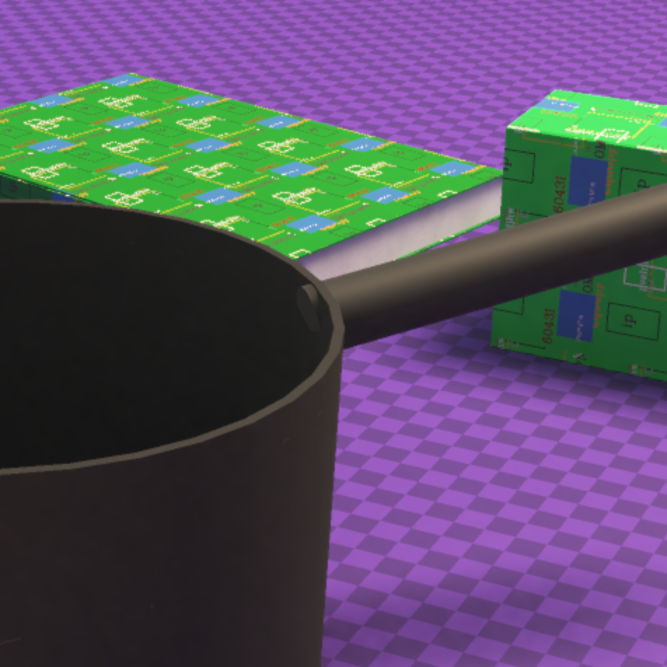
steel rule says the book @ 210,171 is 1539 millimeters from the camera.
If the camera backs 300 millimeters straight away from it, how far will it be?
Going by the figure you gave, it's 1839 millimeters.
